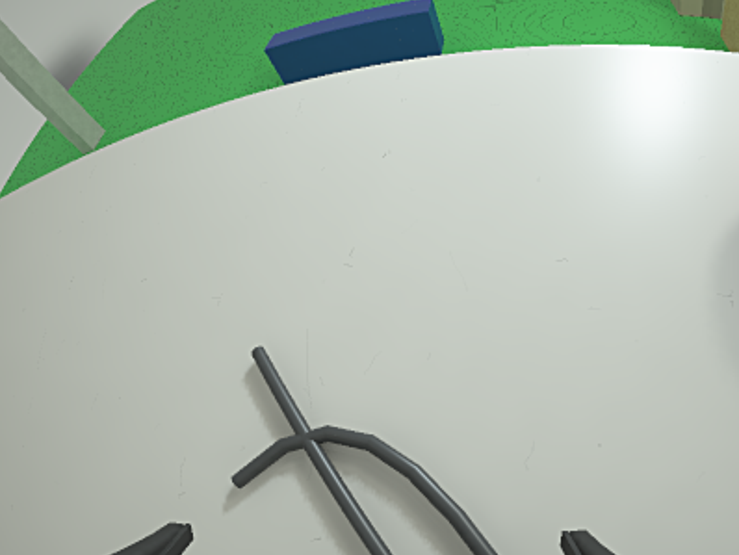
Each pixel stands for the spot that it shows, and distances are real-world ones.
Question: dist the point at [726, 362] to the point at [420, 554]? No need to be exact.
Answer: About 14 cm apart.

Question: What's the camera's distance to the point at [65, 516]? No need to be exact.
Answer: About 21 cm.

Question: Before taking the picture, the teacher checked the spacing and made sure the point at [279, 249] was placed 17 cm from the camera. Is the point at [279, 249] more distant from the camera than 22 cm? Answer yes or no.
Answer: no

